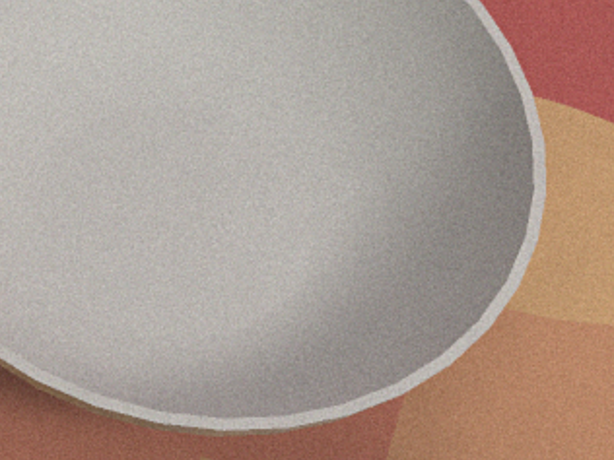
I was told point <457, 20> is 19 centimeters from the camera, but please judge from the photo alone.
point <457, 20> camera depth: 75.8 centimeters
